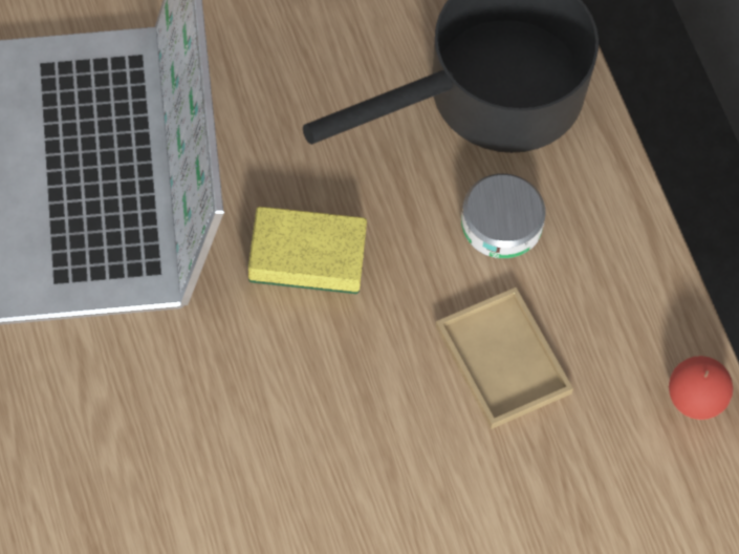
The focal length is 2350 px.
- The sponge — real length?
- Approx. 0.11 m
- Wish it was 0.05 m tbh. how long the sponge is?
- Approx. 0.11 m
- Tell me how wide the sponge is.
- Approx. 0.08 m
